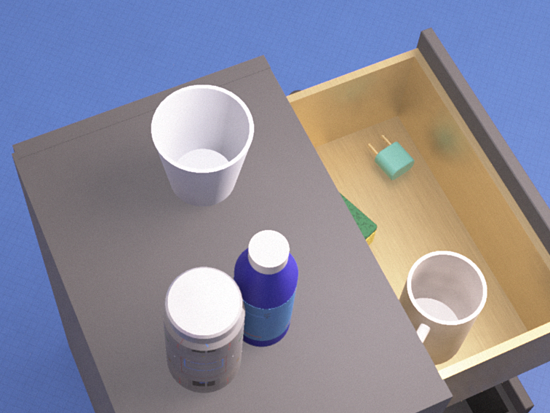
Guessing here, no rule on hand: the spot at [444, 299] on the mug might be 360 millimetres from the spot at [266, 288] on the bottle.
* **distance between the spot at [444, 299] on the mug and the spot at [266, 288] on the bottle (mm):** 337
